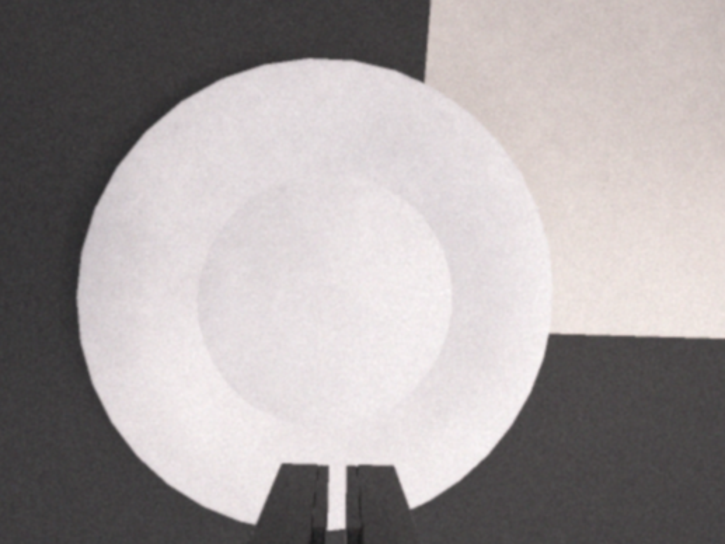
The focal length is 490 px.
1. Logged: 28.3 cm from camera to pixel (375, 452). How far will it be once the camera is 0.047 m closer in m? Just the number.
0.236
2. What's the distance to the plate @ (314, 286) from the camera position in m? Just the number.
0.273
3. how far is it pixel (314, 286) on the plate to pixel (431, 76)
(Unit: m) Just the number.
0.135
